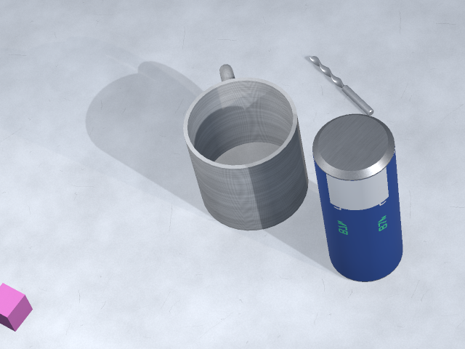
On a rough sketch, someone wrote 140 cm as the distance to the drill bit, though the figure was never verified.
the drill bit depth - 103.6 cm
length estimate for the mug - 12.4 cm
